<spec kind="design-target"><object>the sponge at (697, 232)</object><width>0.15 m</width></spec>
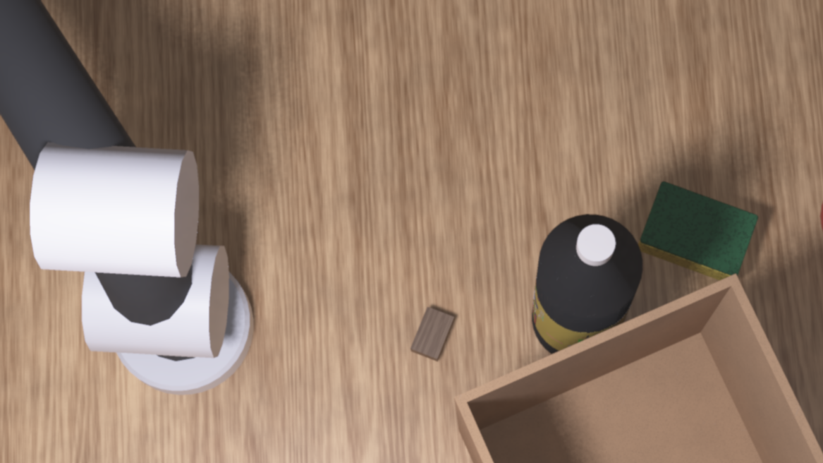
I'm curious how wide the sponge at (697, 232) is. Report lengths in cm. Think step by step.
Depth: about 163.8 cm
Opposite edges: (649, 215), (746, 250)
Size in pixels = sqrt((746 - 649)^2 + (250 - 215)^2) = 103 px
Focal length: about 1710 px
Actual size = depth * size in pixels / focal length = 163.8 * 103 / 1710 = 9.9 cm
